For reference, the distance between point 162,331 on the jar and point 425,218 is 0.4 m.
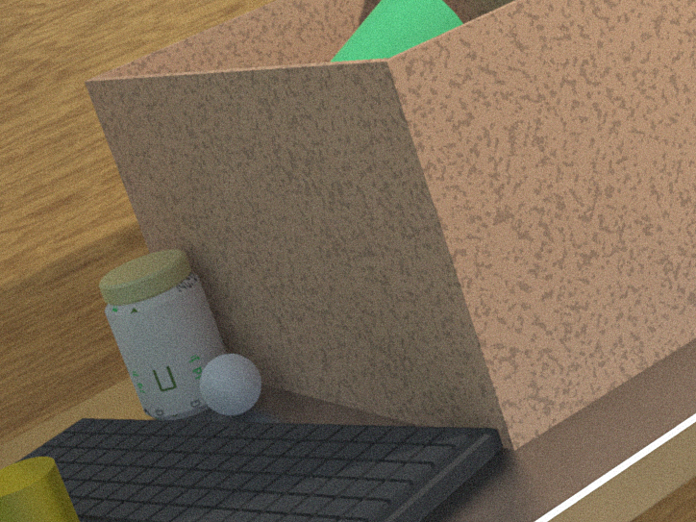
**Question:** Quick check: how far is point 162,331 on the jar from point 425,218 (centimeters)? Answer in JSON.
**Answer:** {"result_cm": 40}

